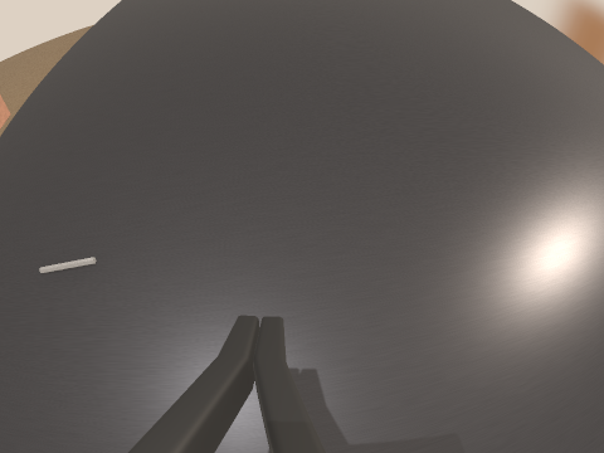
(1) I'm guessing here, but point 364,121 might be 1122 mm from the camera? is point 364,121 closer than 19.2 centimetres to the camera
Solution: no
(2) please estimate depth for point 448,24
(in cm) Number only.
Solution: 42.2
